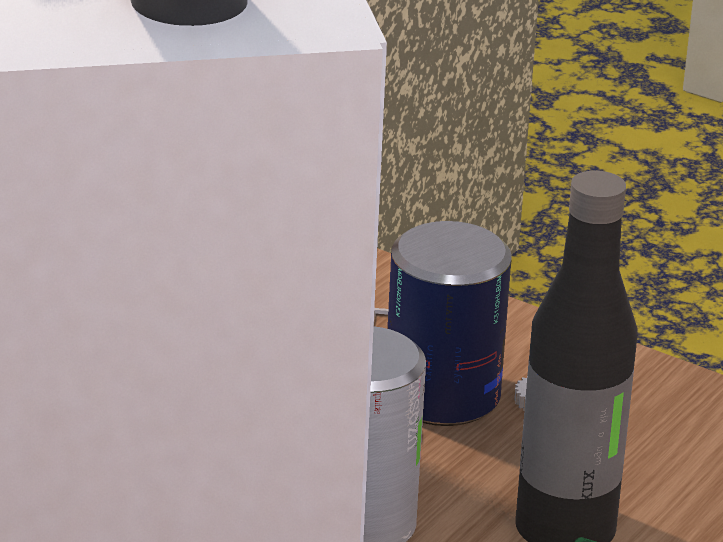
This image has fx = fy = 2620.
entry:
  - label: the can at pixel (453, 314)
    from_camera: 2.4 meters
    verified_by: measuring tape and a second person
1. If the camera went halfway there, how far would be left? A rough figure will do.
1.2 meters
